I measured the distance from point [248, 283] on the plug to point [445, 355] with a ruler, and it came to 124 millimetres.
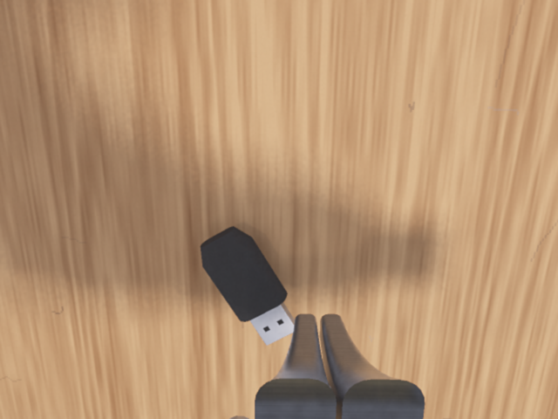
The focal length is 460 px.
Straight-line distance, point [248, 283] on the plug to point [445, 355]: 124 millimetres.
